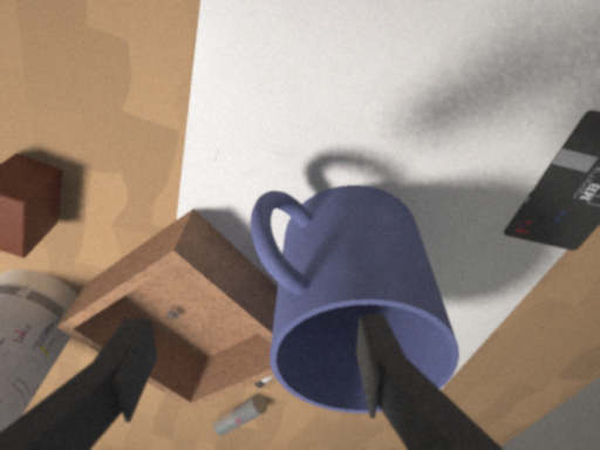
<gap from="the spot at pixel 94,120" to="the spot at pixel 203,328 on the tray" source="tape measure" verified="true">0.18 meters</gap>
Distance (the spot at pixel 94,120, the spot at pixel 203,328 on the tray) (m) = 0.18
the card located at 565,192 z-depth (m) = 0.235
